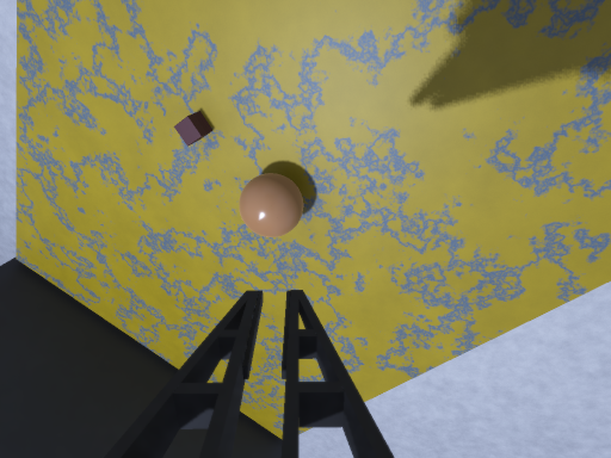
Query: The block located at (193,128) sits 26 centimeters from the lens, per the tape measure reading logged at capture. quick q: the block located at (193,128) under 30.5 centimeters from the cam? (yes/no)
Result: yes
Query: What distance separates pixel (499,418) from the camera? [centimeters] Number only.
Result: 120.8
